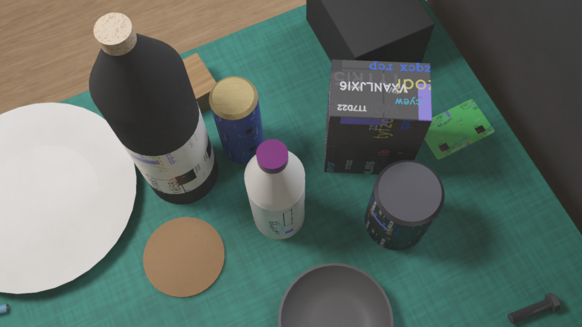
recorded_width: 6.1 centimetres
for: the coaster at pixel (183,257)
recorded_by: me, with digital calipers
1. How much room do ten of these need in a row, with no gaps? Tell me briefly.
That comes to 61 centimetres.
